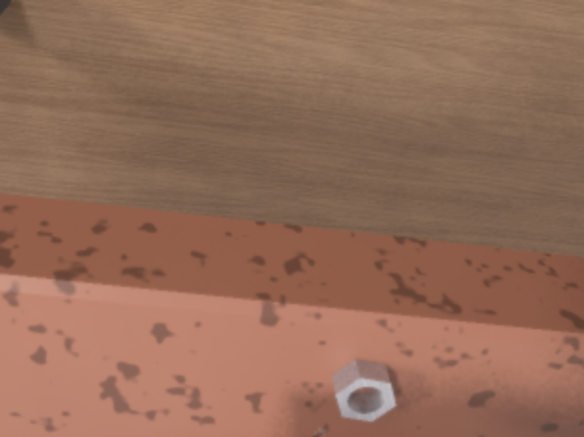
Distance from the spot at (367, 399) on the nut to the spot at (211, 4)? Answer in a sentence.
The vector from the spot at (367, 399) on the nut to the spot at (211, 4) has a length of 36.5 inches.
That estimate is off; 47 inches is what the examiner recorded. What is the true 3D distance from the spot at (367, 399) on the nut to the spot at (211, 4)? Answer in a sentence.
The vector from the spot at (367, 399) on the nut to the spot at (211, 4) has a length of 47 inches.
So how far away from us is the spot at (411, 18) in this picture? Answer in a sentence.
The depth of the spot at (411, 18) is 52.6 inches.
